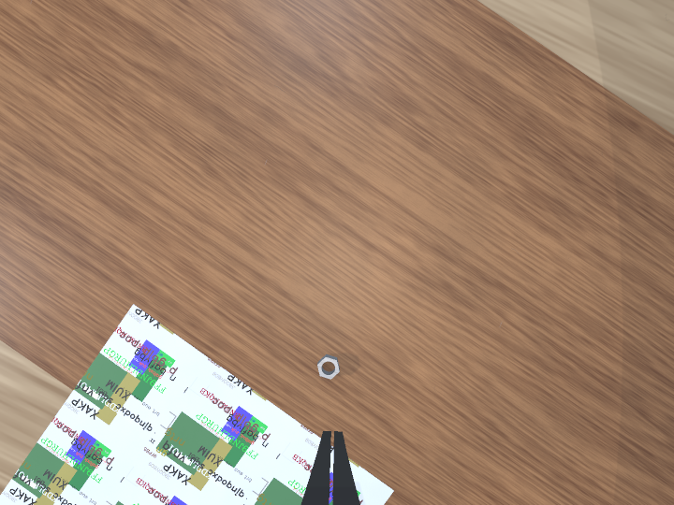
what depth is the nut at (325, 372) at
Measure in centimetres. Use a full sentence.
The camera is separated from the nut at (325, 372) by 26.6 cm.
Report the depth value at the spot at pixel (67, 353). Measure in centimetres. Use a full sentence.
The camera sees the spot at pixel (67, 353) at a depth of 27.3 cm.
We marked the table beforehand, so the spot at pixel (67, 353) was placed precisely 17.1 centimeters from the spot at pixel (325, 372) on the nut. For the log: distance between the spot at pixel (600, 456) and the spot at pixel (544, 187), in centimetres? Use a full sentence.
Measured point to point, the spot at pixel (600, 456) and the spot at pixel (544, 187) are 17.8 cm apart.
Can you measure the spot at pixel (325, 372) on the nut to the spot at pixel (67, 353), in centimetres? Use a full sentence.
The straight-line distance between the spot at pixel (325, 372) on the nut and the spot at pixel (67, 353) is 17.1 cm.
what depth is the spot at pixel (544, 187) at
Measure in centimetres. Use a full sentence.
The range from the camera to the spot at pixel (544, 187) is 26.3 cm.
